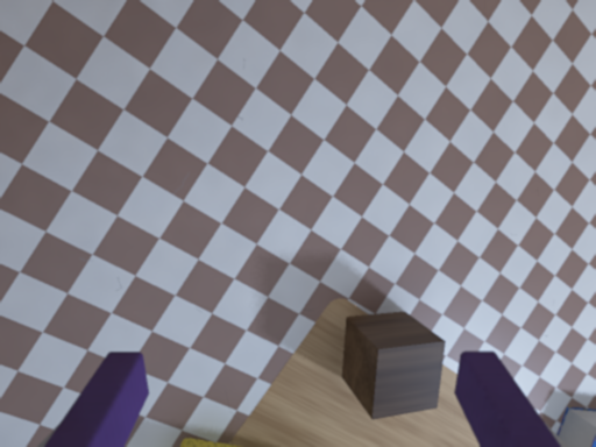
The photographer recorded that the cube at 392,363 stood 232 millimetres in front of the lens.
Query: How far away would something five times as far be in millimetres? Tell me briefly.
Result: Going by the figure you gave, it's 1160 millimetres.
